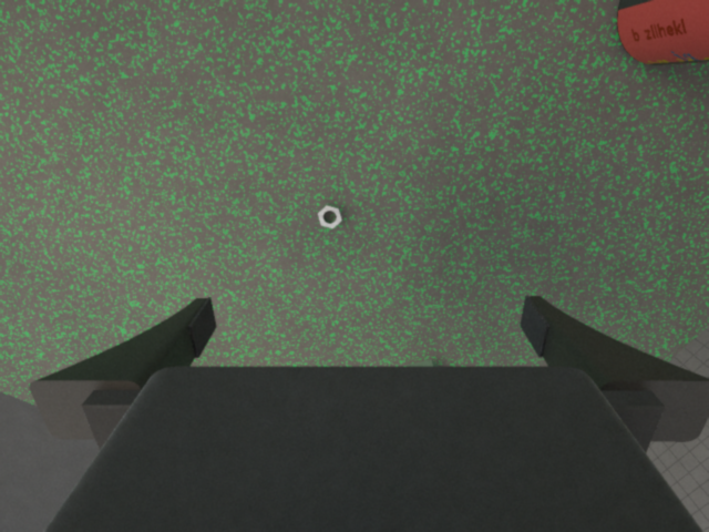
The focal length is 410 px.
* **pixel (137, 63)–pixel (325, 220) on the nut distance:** 13.1 cm
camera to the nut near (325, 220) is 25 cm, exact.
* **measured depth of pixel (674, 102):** 22.4 cm
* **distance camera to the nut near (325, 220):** 25 cm
